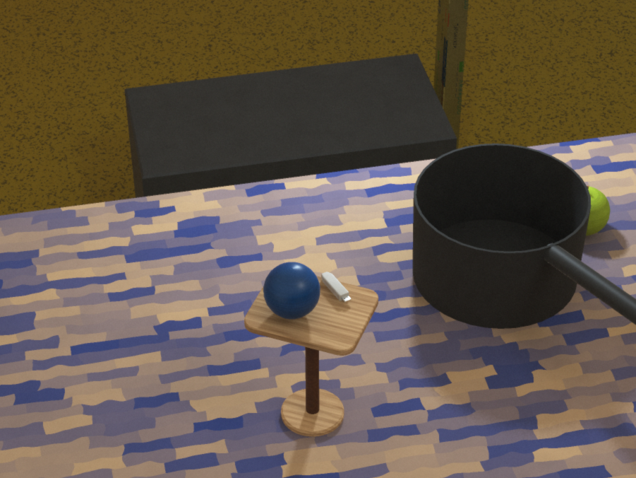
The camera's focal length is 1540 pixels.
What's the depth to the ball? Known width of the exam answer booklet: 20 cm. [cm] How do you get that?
True size ≈ 5.5 cm
Edge pixels: (271, 270), (311, 310)
Size in pixels = sqrt((311 - 271)^2 + (310 - 270)^2) = 57 px
Distance from the camera = focal length * true size / size in pixels = 1540 * 5.5 / 57 = 148.6 cm
